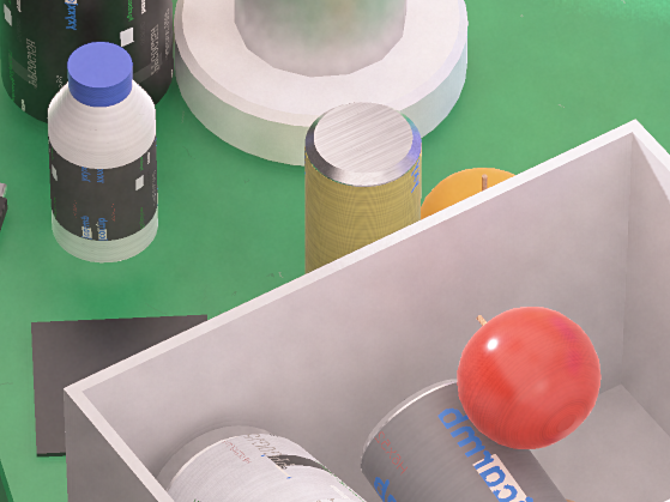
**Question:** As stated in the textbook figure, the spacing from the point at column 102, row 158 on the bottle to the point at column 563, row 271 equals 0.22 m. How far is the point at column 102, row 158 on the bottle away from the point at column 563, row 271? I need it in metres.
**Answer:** 0.22 m.

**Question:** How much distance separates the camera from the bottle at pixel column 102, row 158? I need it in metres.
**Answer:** 3.07 m.

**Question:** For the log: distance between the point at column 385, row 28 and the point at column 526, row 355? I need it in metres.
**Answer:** 0.32 m.

